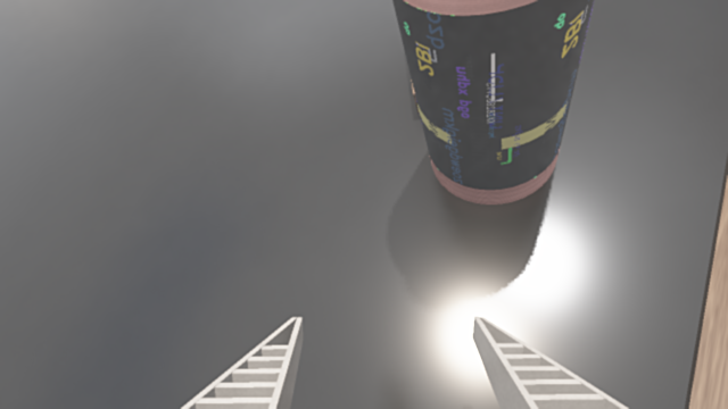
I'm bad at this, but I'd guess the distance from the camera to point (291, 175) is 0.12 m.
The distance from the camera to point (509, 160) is 0.17 m.
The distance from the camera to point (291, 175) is 0.26 m.
